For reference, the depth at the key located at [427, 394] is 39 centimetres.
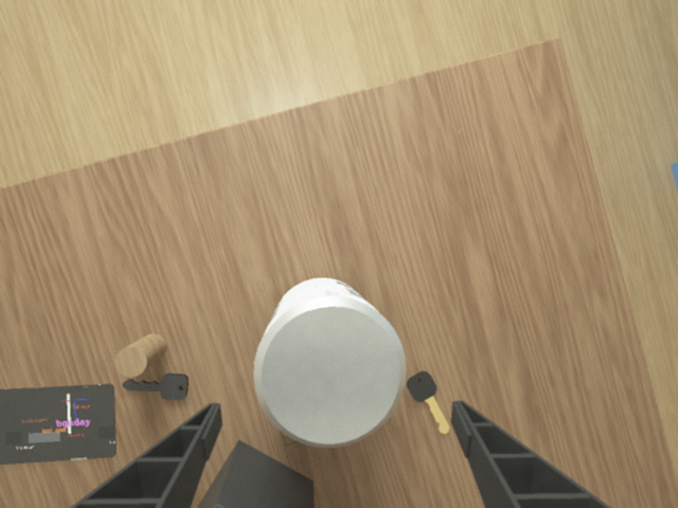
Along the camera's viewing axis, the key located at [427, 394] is 39 centimetres out.
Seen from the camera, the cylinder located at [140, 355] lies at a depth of 32.2 centimetres.
